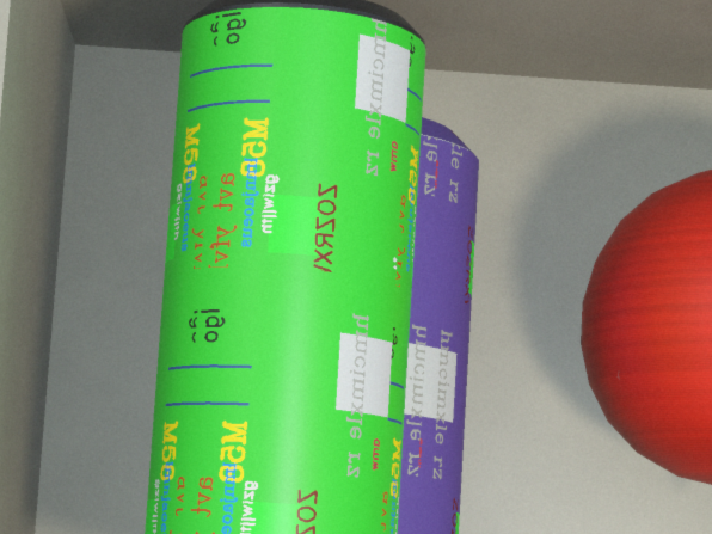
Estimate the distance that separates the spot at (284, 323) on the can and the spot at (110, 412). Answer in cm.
Roughly 12.6 centimeters.
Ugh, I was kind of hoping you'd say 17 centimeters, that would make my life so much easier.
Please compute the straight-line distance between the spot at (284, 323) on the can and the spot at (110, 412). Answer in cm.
Roughly 12.6 centimeters.
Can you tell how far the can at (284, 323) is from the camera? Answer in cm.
Roughly 40.3 centimeters.
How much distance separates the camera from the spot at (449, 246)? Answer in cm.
Roughly 47.2 centimeters.
